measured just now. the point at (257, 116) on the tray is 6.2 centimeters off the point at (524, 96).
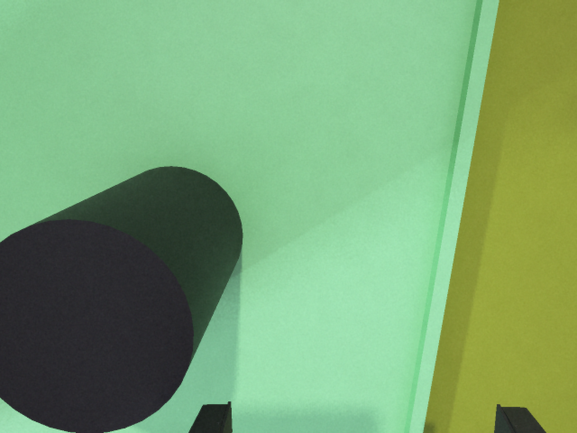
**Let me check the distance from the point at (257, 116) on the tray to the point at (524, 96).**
6.2 centimeters.

